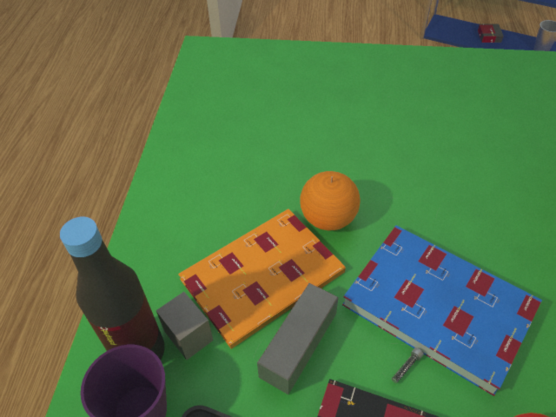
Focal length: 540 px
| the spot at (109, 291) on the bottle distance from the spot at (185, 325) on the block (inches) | 4.9 |
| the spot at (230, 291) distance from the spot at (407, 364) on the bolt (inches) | 8.8 |
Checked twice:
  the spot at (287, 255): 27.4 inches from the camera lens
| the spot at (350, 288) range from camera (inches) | 25.7 |
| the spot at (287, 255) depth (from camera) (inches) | 27.4 |
